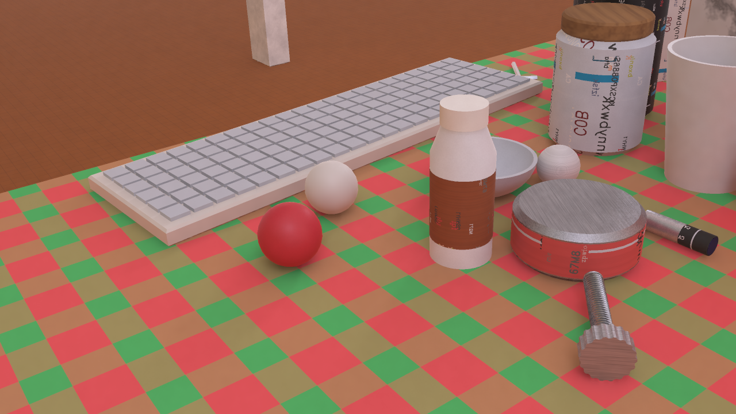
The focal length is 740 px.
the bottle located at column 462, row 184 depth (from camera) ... 18 inches.
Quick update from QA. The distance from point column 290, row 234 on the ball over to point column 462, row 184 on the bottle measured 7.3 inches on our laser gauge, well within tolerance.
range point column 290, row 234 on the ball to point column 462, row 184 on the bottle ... 7.3 inches.
